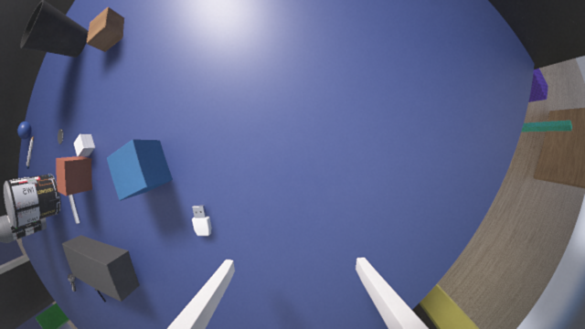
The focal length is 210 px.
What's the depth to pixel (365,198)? approximately 18.5 cm
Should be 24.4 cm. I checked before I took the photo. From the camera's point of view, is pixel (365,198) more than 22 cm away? yep
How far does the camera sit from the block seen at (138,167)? approximately 19.1 cm
